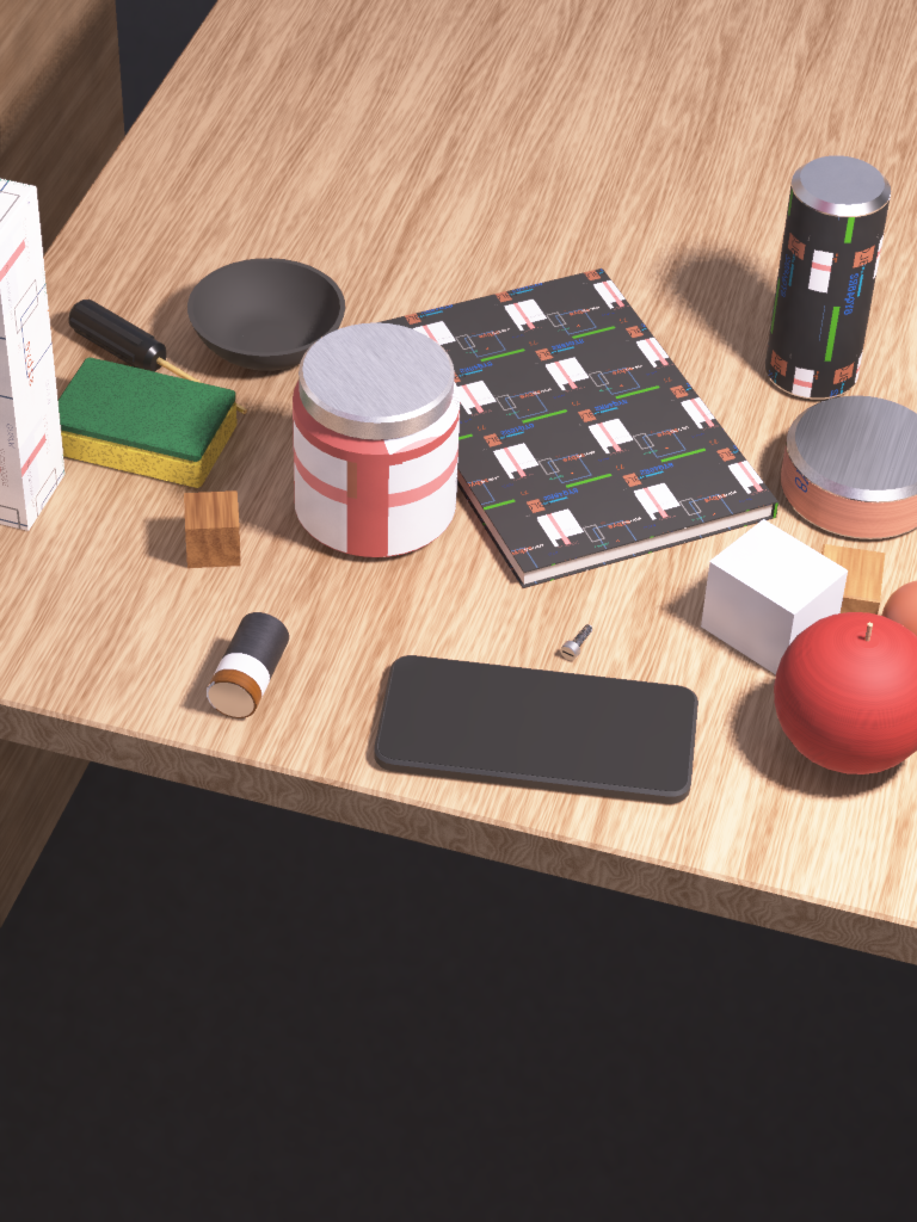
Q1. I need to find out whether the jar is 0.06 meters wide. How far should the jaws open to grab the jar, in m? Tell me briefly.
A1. Around 0.08 meters, I'd say.

